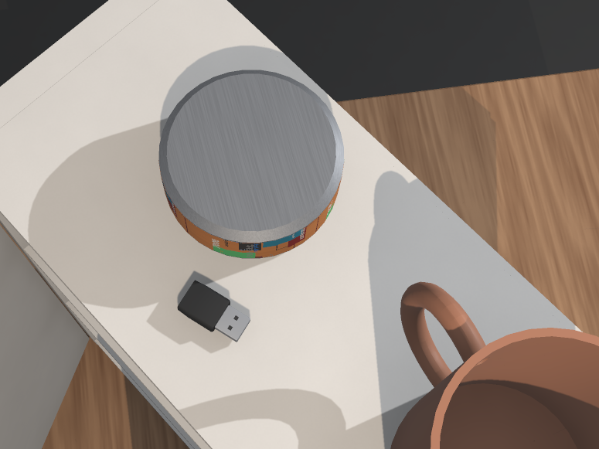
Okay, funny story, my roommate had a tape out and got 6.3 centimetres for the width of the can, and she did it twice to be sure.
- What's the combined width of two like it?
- That would be 12.6 centimetres.
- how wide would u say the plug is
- 1.2 centimetres wide.
